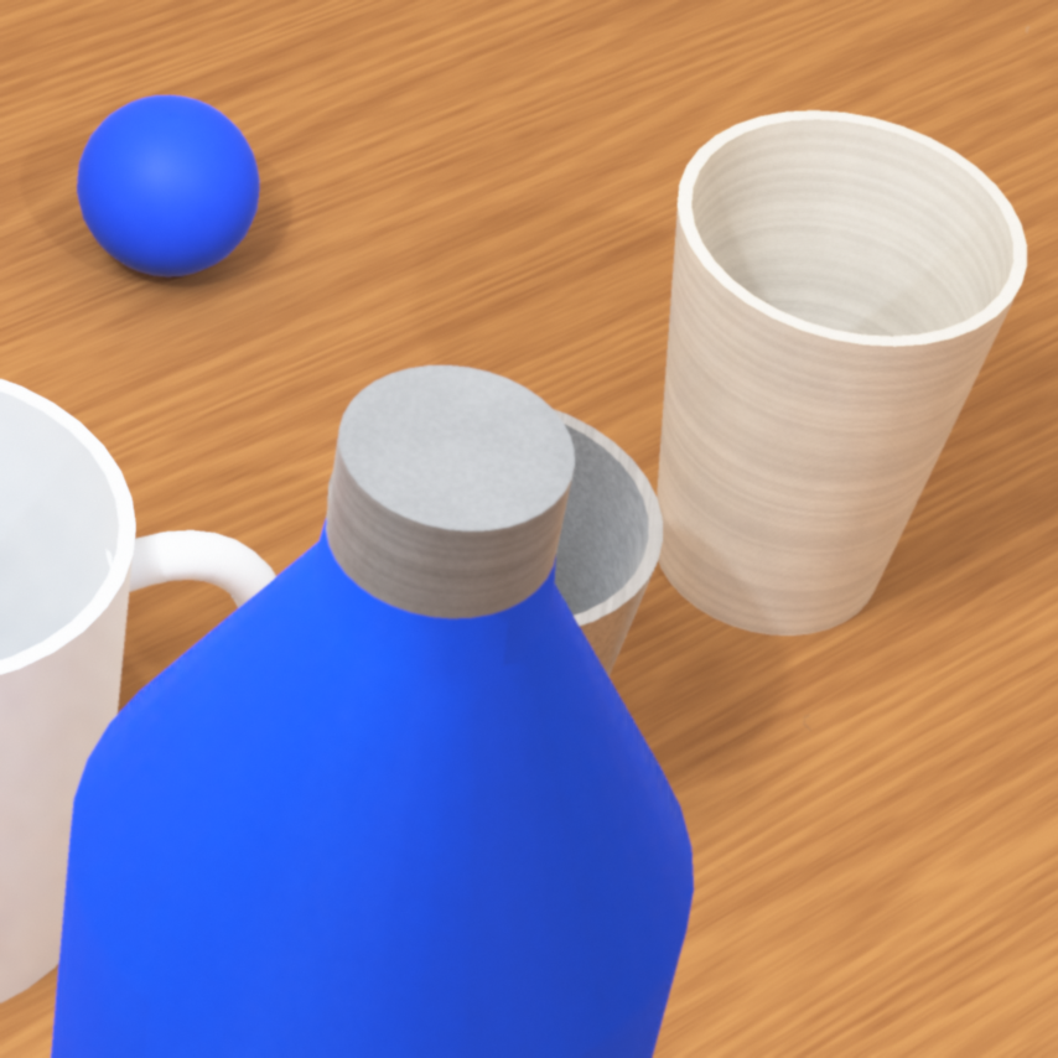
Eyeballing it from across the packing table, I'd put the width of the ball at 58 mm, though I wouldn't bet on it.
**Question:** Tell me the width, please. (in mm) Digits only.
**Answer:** 45

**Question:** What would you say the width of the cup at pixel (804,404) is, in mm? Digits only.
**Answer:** 70

